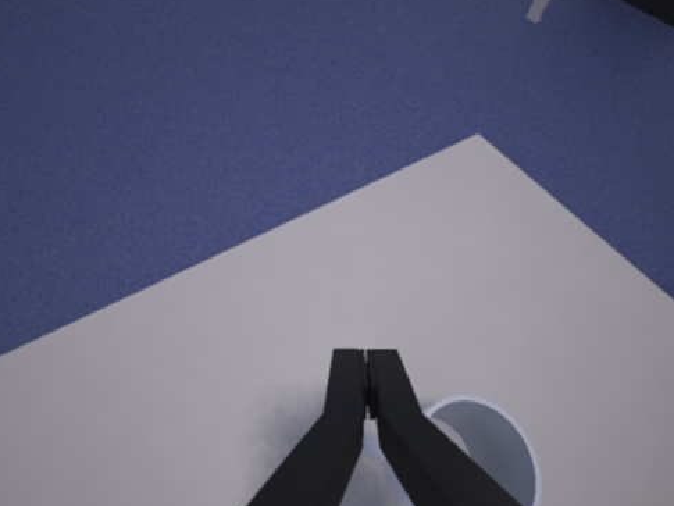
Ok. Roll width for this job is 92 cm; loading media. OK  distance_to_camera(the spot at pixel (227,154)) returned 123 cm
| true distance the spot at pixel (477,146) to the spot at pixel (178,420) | 43 cm |
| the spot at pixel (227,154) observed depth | 123 cm |
